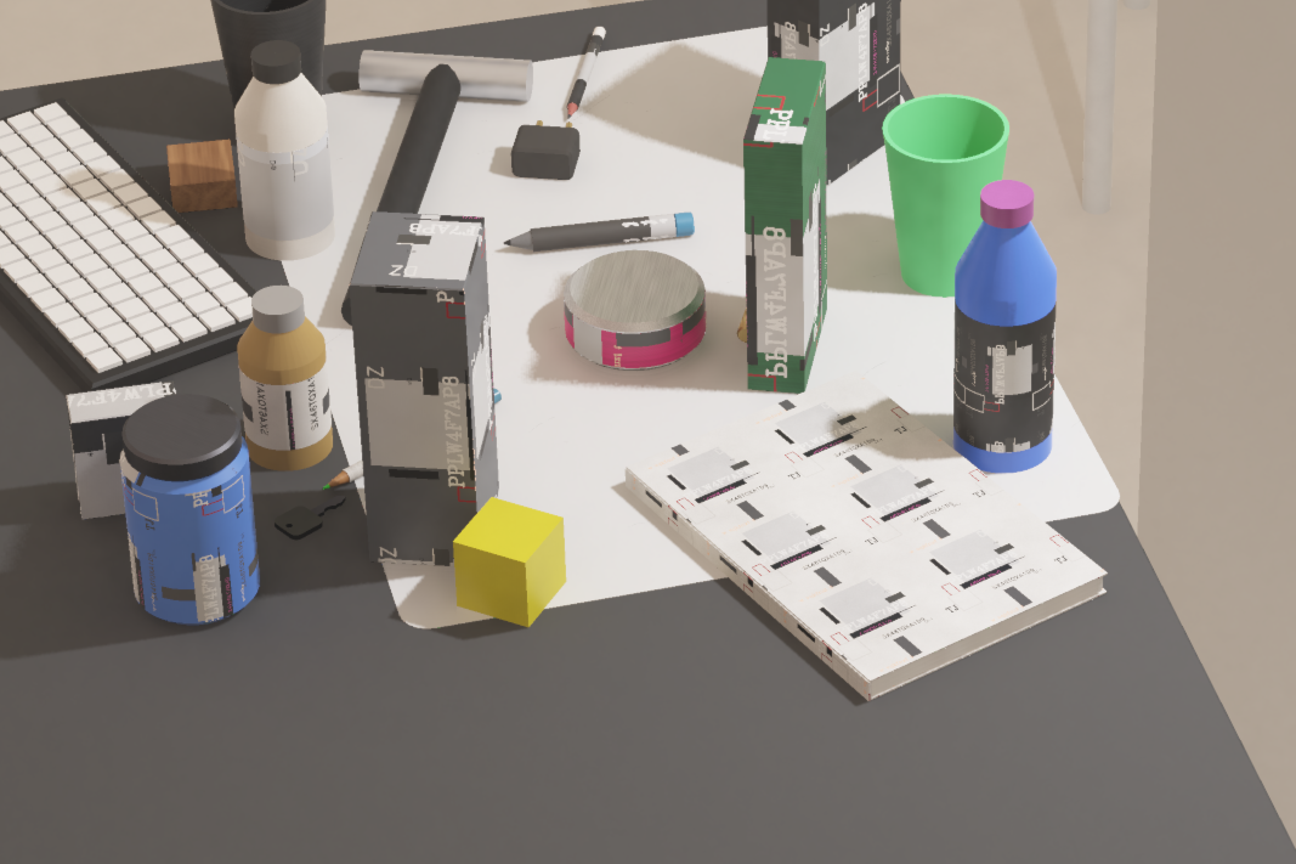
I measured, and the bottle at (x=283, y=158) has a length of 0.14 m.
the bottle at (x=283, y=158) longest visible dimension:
0.14 m.
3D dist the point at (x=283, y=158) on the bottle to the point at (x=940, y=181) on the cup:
0.4 m.
